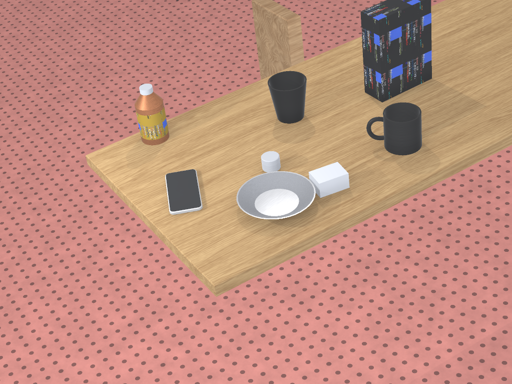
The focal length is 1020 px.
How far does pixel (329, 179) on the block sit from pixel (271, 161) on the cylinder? 0.15m.
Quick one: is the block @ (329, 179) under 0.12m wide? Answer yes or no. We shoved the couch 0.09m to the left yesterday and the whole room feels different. Yes.
